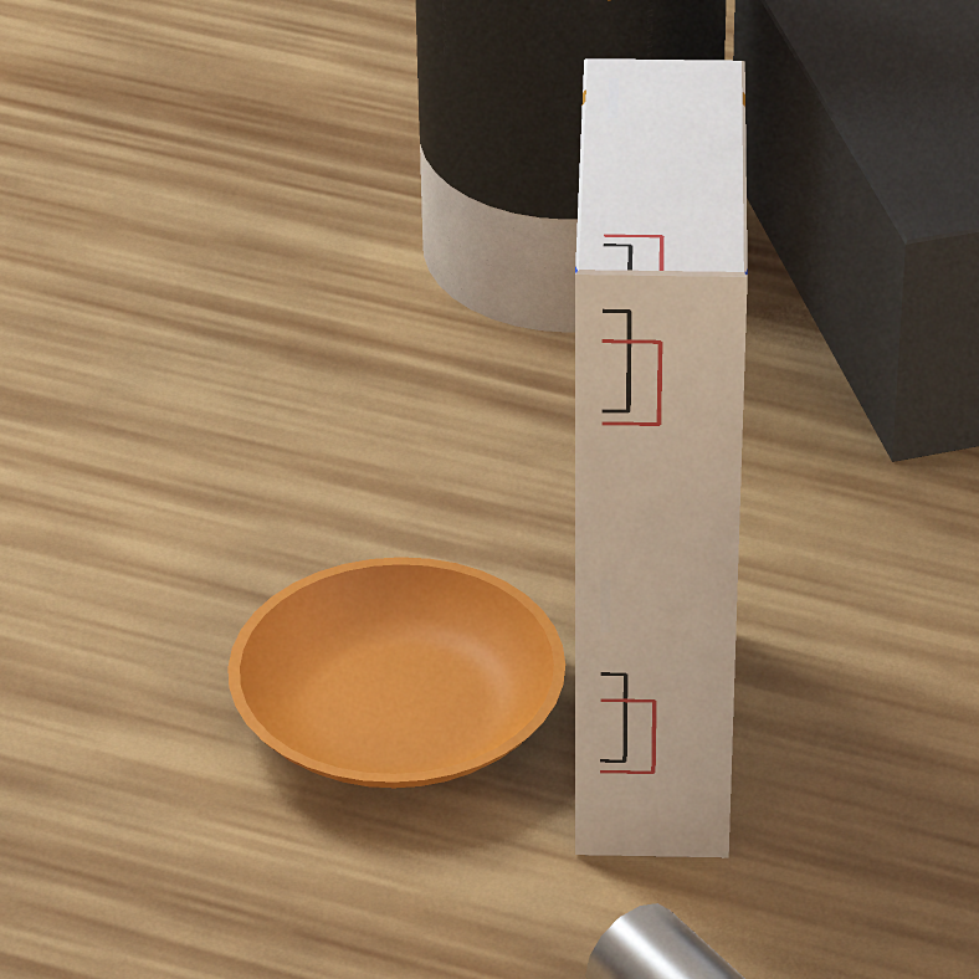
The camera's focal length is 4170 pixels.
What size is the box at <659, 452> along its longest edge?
close to 19.8 cm
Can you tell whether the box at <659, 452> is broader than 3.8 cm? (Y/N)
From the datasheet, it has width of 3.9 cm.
Y.
